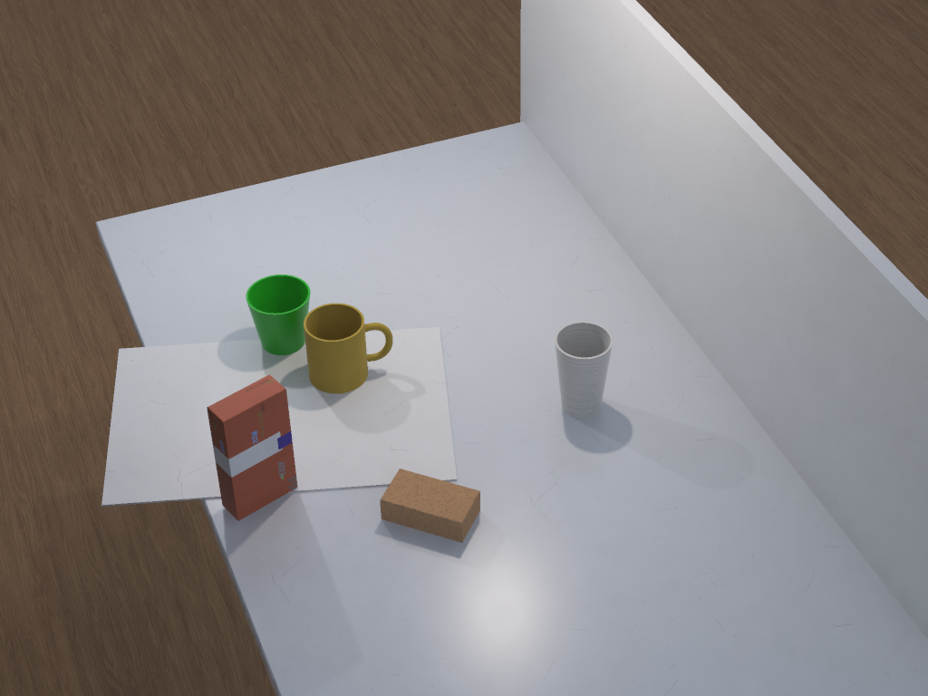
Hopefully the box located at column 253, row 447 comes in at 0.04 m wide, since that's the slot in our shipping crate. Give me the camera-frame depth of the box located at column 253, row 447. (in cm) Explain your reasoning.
Real size ≈ 9.8 cm
Edge pixels: (214, 454), (292, 441)
Size in pixels = √((292 - 214)² + (454 - 441)²) = 79 px
Focal length ≈ 1680 px
Depth = focal length · real size / size in pixels = 1680 · 9.8 / 79 = 208.4 cm
